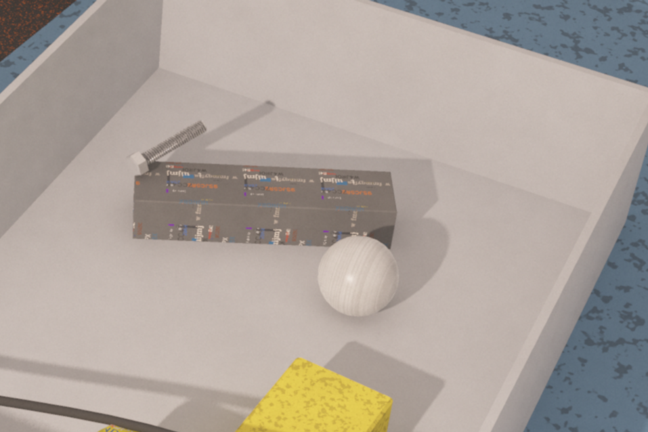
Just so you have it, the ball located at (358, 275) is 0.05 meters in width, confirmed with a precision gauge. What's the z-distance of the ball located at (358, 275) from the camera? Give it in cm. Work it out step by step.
Real size ≈ 5.0 cm, as given
Opposite edges: (318, 275), (398, 275)
Size in the image = 398 − 318 = 80 px
Focal length ≈ 1790 px
Distance = focal length × real size ÷ size in the image = 1790 × 5.0 ÷ 80 = 111.9 cm
